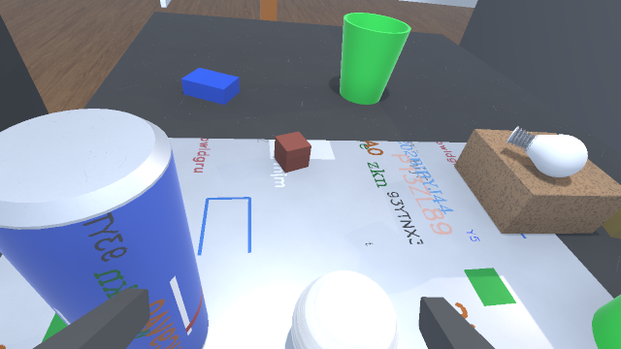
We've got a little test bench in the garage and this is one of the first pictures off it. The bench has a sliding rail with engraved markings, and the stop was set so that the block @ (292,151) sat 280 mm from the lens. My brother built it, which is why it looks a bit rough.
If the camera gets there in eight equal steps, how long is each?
It works out to 35 mm.

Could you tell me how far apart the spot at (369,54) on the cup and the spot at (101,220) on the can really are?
It comes to 354 mm.

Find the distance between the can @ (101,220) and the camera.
The camera is 79 mm from the can @ (101,220).

